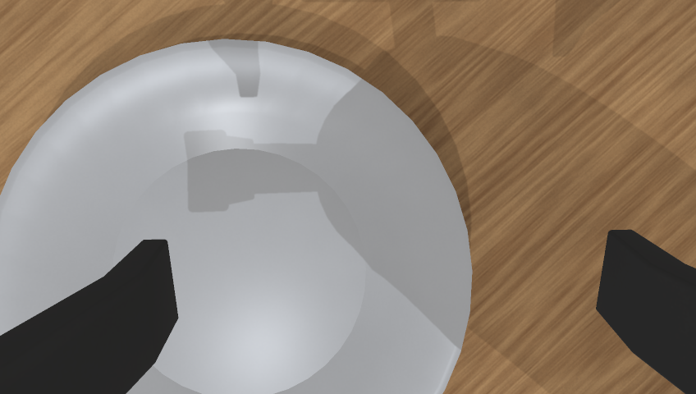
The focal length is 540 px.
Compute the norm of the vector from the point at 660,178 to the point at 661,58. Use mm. 49 millimetres
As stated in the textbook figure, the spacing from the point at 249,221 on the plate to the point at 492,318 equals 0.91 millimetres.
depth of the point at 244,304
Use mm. 211 millimetres
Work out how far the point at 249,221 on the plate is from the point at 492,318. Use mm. 0.91 millimetres can't be right. It looks like about 106 millimetres.
